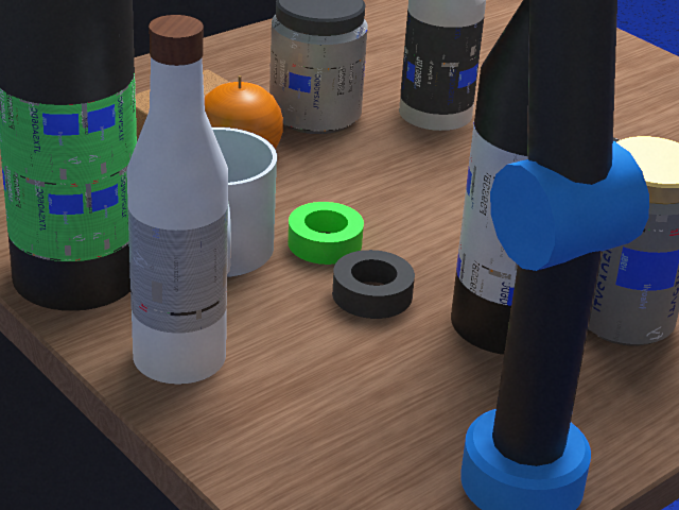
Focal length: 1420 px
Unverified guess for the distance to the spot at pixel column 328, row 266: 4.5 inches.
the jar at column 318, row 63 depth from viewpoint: 44.6 inches.
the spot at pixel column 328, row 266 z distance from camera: 39.9 inches.
